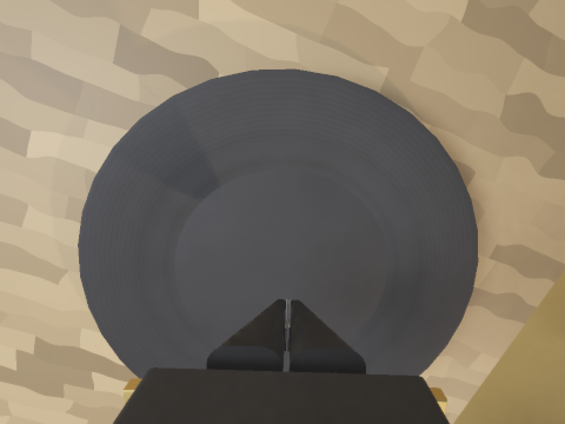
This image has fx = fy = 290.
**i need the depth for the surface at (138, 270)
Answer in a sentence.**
The z-distance from the camera to the surface at (138, 270) is 19.2 cm.

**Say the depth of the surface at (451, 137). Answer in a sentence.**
Relative to the camera, the surface at (451, 137) sits at a depth of 17.6 cm.

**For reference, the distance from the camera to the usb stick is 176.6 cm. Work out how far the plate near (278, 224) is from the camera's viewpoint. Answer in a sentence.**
Relative to the camera, the plate near (278, 224) sits at a depth of 18.9 cm.

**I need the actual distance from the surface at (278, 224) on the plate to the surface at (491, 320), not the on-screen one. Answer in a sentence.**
The 3D distance between the surface at (278, 224) on the plate and the surface at (491, 320) comes to 18.4 cm.

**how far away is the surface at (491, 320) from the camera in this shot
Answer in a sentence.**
The surface at (491, 320) has a depth from the camera of 21.6 cm.

